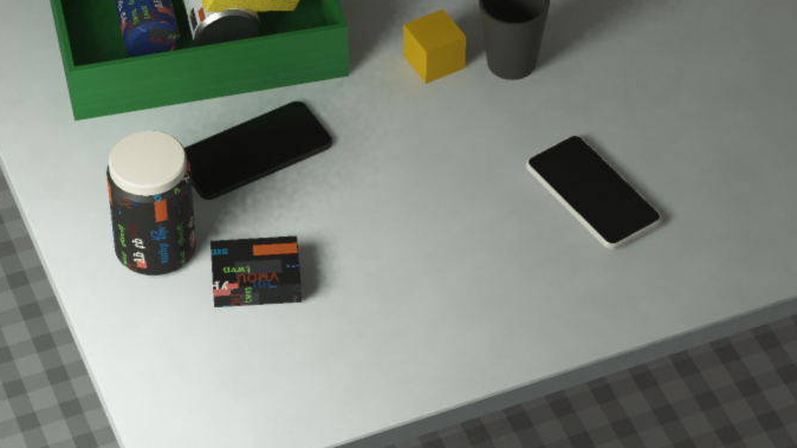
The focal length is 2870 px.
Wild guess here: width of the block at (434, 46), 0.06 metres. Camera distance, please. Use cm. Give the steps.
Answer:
Actual size ~ 7.0 cm
Edges: (405, 57), (463, 34)
Size in the image = sqrt((463 - 405)**2 + (57 - 34)**2) = 62 px
Distance = focal length * actual size / size in the image = 2870 * 7.0 / 62 = 324.0 cm
